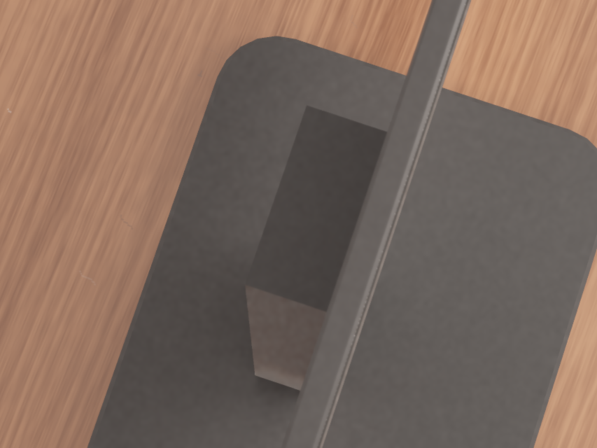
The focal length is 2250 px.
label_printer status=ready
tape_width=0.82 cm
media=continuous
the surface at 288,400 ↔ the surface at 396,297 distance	6.1 cm
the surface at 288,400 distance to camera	90.2 cm
